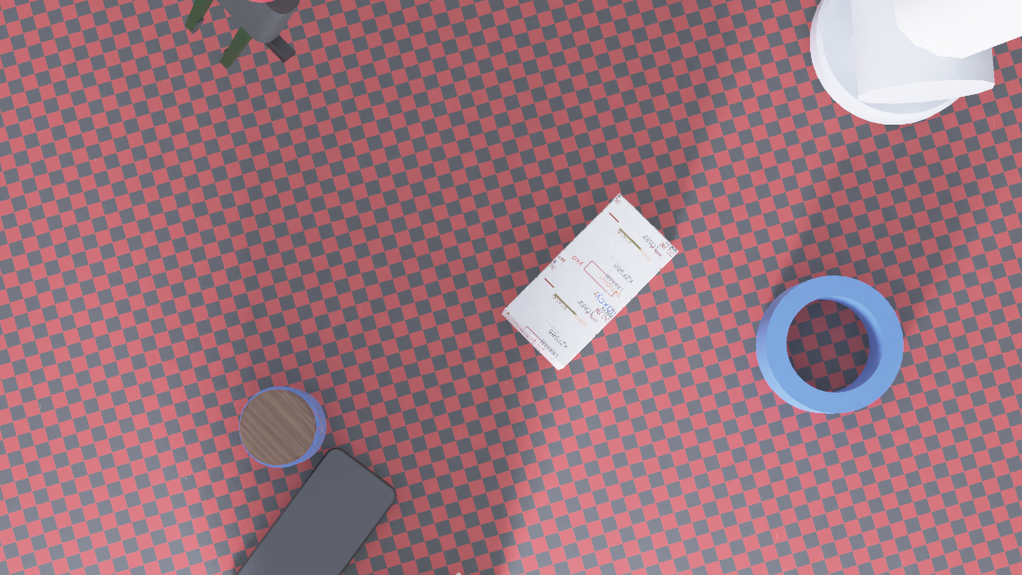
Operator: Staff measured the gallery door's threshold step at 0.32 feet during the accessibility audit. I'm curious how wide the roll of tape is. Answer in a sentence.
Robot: I'd put it at 0.4 feet.
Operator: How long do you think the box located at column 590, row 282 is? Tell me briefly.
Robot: Roughly 0.4 feet.
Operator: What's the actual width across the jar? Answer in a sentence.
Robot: My estimate is 0.2 feet.
